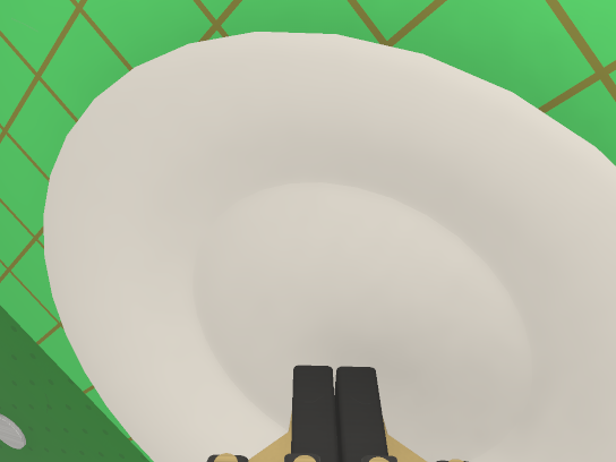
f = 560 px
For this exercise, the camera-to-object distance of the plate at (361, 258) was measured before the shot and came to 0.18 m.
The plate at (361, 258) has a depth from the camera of 0.18 m.
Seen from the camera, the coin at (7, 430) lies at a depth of 0.38 m.
